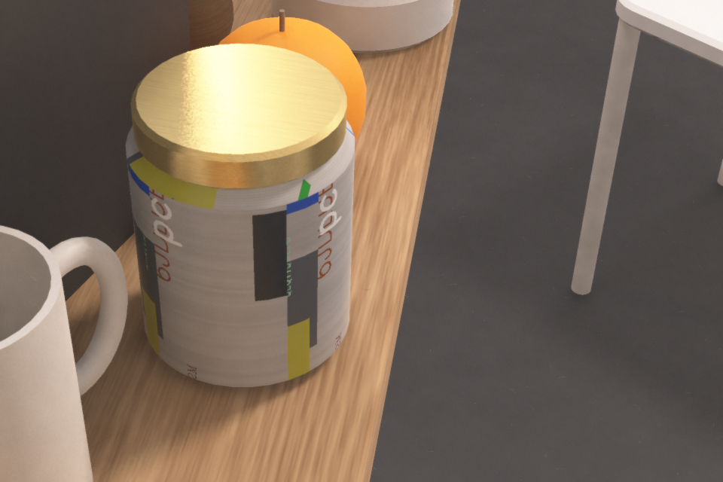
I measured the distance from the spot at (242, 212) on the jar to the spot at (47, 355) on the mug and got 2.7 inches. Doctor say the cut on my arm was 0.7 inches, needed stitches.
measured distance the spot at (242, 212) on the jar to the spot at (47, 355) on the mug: 2.7 inches.
